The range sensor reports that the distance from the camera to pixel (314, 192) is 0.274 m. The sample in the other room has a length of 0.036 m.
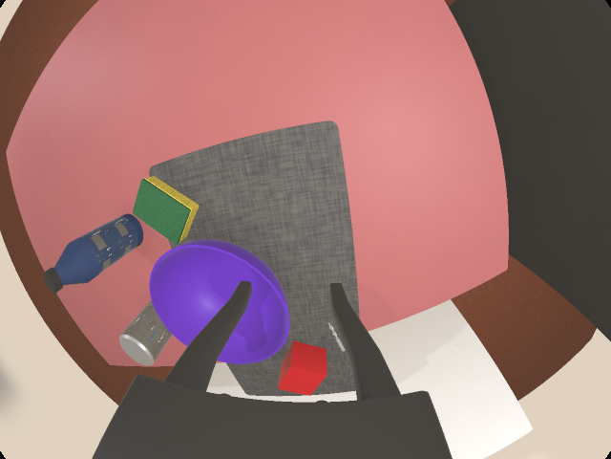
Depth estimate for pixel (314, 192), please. 0.274 m
